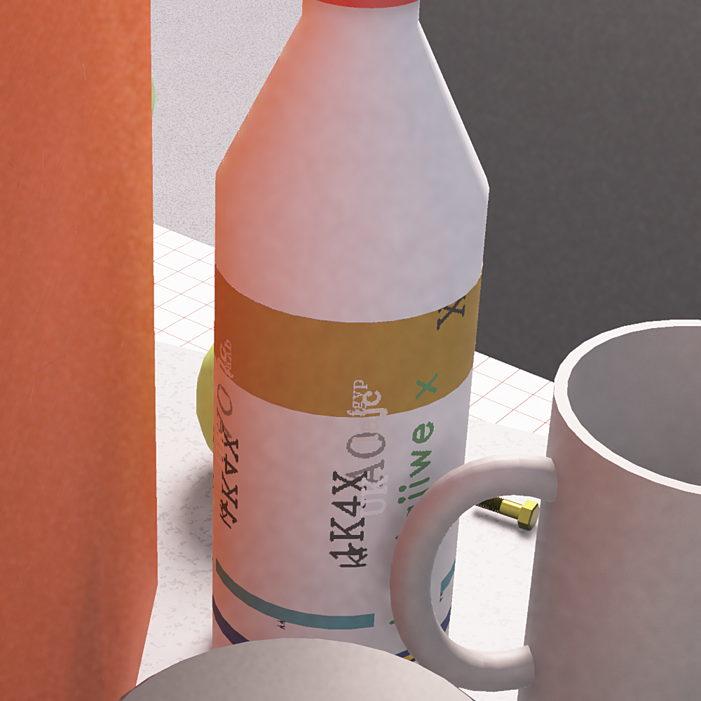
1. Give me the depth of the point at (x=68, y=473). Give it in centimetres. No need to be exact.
~35 centimeters
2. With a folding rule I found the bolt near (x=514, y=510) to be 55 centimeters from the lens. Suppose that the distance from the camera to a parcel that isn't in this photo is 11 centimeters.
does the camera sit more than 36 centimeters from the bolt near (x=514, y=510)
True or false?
true
